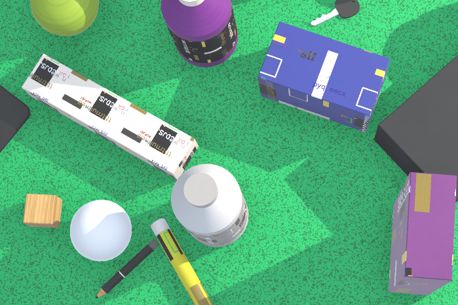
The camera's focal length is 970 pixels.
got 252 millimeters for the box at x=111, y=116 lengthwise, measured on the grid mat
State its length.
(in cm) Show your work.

Actual size = 25.2 cm (from the question)
No estimate is needed, so the answer is 25.2 cm.
